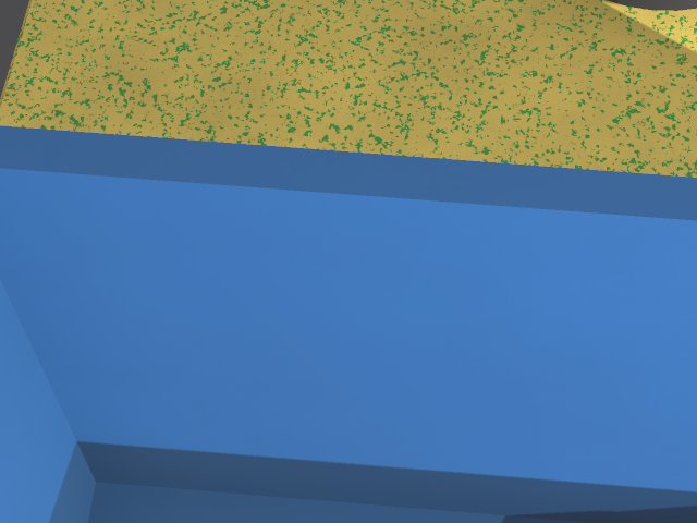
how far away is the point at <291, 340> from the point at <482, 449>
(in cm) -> 9.4 centimetres
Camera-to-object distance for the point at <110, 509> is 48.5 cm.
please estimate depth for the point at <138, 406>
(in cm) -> 42.1 centimetres
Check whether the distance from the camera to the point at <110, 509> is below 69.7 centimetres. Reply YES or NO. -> YES
